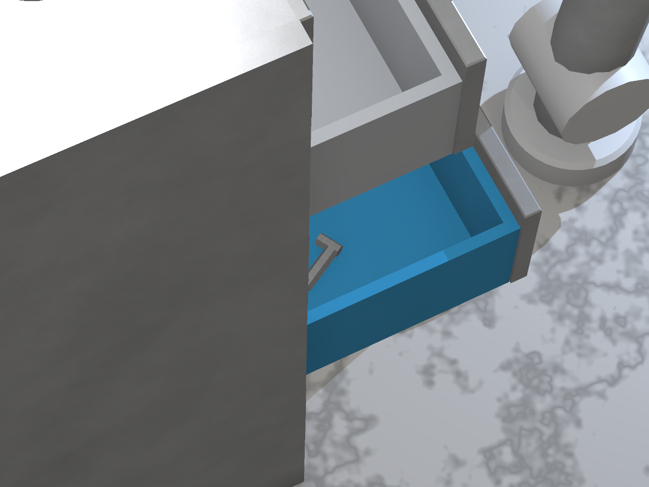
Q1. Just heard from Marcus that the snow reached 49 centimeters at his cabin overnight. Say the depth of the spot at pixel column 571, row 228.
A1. 167 centimeters

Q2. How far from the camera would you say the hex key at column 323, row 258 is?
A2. 149.9 centimeters

